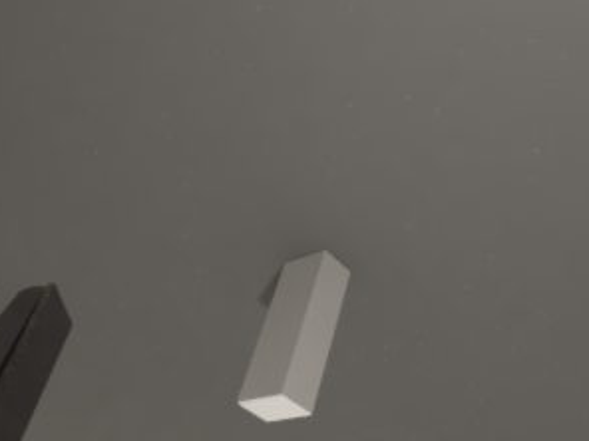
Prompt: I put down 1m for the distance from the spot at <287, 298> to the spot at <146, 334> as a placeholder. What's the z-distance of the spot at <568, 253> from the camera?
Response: Approx. 1.56m.

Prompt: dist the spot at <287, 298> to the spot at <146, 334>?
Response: Approx. 0.85m.

